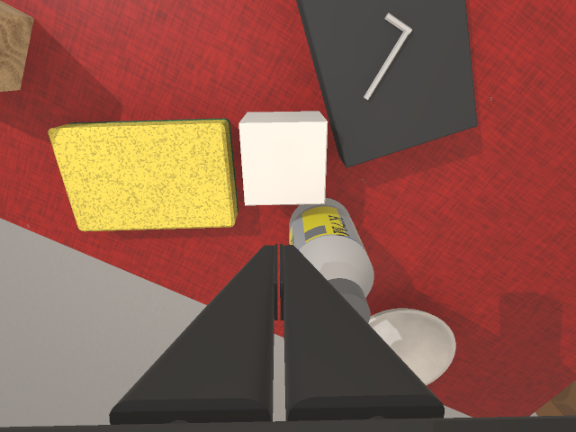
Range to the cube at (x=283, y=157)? 0.193 m or so.
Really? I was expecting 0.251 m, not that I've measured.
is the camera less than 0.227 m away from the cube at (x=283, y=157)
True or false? true
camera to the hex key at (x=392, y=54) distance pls Estimated at 0.184 m.
